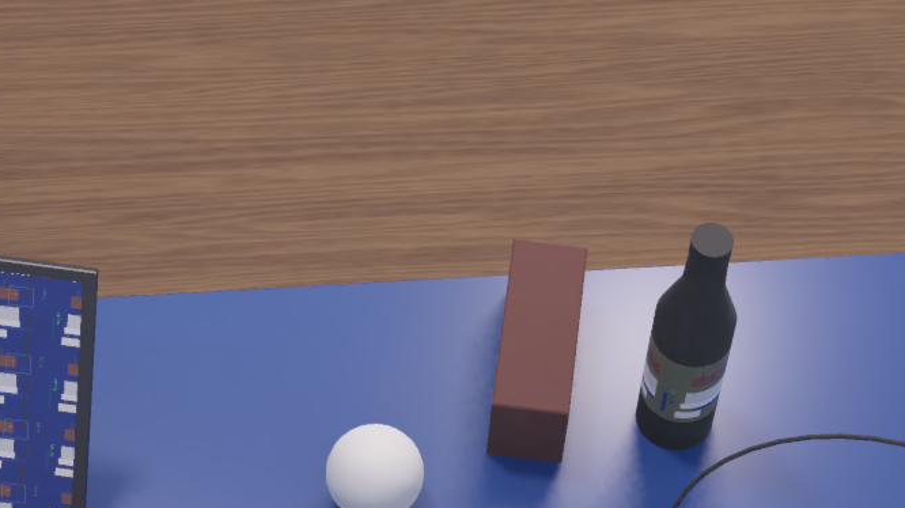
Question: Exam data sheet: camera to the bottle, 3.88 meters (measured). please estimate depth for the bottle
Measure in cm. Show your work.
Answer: Depth = 388.0 cm (given)
No estimate is needed, so the answer is 388.0 cm.
